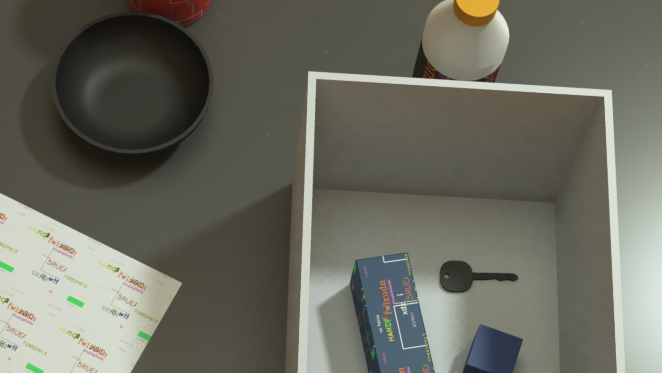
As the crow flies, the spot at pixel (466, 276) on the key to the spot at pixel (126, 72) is 29.7 cm.
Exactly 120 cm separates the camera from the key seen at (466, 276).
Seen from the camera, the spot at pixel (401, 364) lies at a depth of 112.7 cm.
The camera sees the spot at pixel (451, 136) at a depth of 114.5 cm.
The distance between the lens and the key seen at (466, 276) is 120 cm.
